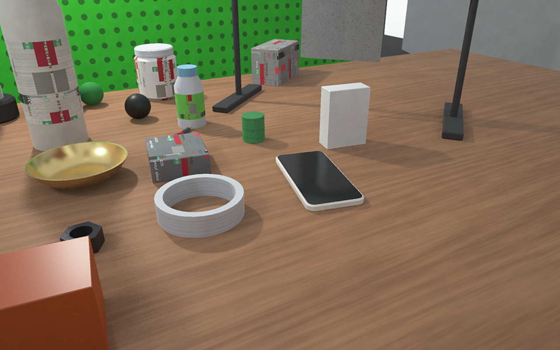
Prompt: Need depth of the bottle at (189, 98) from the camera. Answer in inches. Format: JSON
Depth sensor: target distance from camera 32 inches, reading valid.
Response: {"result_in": 32}

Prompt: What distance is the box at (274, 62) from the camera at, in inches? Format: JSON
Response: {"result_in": 42.9}

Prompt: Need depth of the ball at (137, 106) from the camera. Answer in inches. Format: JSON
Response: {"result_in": 33.8}

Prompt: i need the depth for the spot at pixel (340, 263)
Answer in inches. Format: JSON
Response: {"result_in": 18.5}

